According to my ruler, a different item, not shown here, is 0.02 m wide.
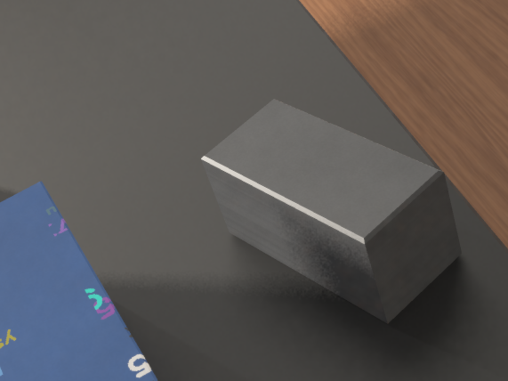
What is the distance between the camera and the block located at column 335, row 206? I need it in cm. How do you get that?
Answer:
Real span ≈ 9.8 cm
Edge pixels: (225, 138), (446, 266)
Apparent span = √((446 - 225)² + (266 - 138)²) = 255 px
Focal length ≈ 1170 px
Distance from the camera = focal length · real span / apparent span = 1170 · 9.8 / 255 = 45.0 cm
